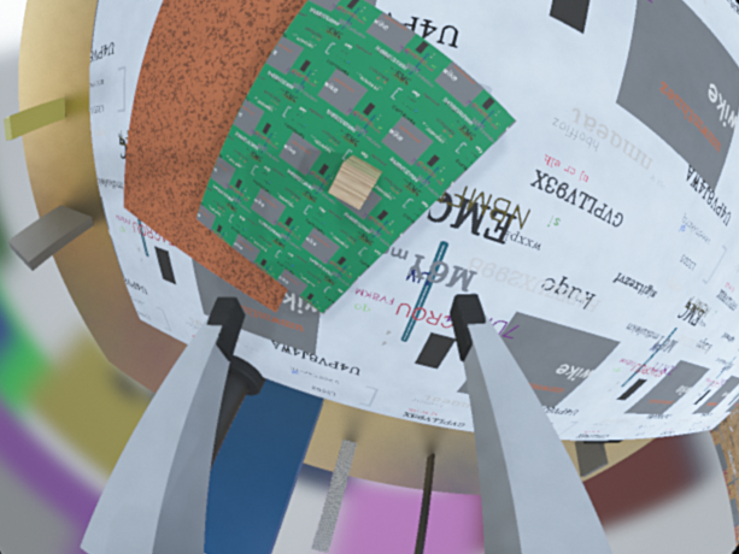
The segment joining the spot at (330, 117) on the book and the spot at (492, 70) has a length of 121mm.
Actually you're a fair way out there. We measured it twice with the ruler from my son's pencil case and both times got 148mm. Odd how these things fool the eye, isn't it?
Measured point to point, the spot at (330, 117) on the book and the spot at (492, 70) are 148mm apart.
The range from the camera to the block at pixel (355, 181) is 218mm.
